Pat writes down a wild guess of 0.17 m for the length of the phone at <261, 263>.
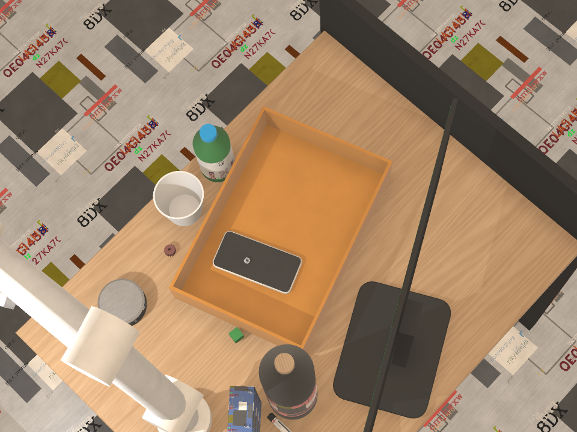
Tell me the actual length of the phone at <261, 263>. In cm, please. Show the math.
Distance ≈ 210.2 cm
Edges: (219, 247), (296, 277)
Apparent size = √((296 - 219)² + (277 - 247)²) = 83 px
Focal length ≈ 1150 px
Actual size = distance · apparent size / focal length = 210.2 · 83 / 1150 = 15.2 cm
